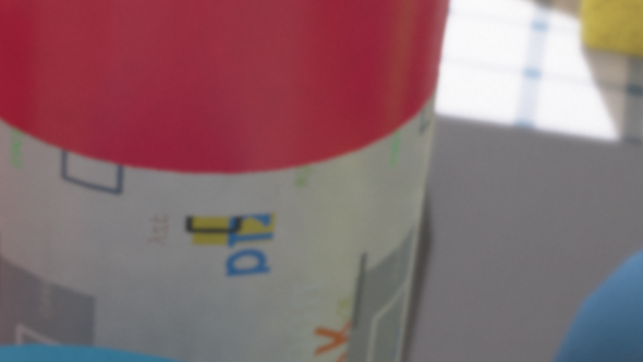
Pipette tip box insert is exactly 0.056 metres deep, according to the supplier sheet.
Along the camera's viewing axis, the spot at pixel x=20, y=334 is 0.218 metres out.
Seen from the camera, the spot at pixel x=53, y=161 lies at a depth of 0.202 metres.
